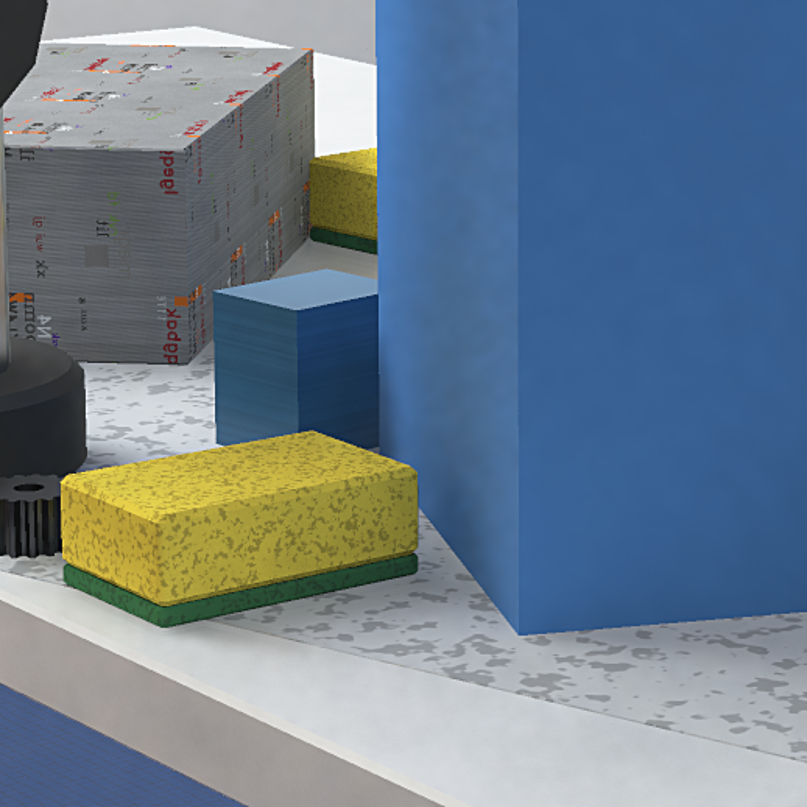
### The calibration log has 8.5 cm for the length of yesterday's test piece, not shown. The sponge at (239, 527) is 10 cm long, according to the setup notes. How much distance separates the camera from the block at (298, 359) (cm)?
About 115.1 cm.

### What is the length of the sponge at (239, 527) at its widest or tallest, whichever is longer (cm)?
10 cm.

